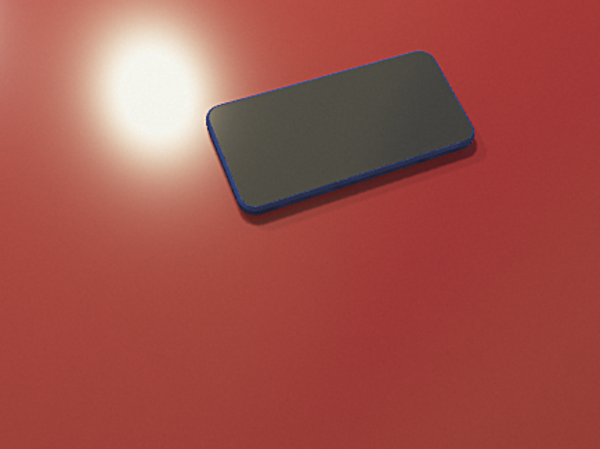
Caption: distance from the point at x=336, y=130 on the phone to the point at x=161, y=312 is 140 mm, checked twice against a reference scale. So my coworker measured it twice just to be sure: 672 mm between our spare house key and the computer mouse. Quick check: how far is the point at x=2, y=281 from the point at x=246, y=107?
Roughly 158 mm.
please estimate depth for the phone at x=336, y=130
Roughly 406 mm.
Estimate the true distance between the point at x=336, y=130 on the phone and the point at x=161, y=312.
140 mm.
